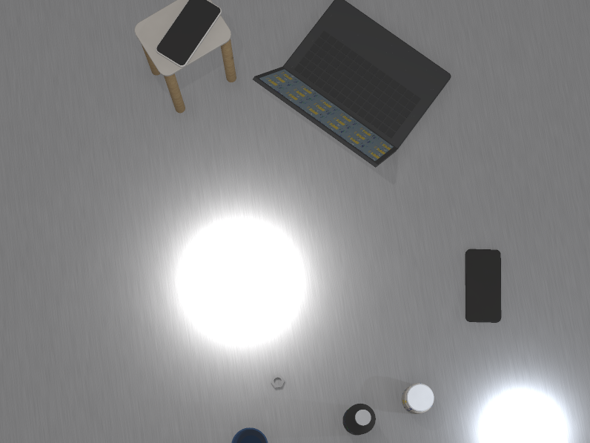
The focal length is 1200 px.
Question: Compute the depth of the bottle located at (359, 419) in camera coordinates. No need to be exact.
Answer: around 8 feet

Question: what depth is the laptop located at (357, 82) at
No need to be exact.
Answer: around 9 feet

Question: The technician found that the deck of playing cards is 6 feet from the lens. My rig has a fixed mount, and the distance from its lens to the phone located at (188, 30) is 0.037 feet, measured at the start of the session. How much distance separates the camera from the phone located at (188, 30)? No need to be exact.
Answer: That 0.037 feet doesn't fit this picture. I'd estimate 8 feet.

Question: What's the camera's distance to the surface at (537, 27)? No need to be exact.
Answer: around 9 feet

